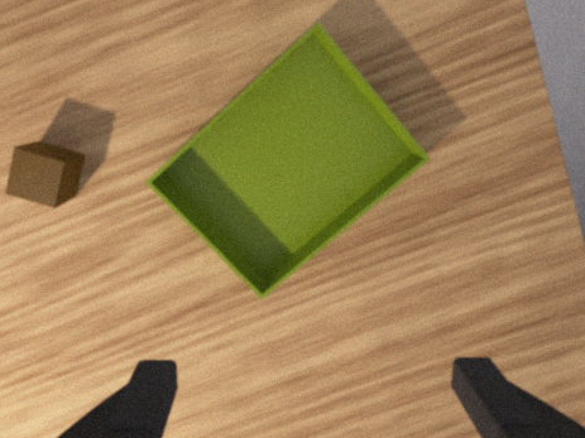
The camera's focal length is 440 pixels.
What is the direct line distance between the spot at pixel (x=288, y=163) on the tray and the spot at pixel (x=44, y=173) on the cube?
About 8.4 inches apart.

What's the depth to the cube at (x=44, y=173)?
The camera is 14.3 inches from the cube at (x=44, y=173).

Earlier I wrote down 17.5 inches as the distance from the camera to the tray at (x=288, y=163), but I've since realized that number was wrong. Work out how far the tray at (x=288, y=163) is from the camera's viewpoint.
It's roughly 16.2 inches from the lens.

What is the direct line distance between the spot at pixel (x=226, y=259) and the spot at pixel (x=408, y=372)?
Close to 9.5 inches.

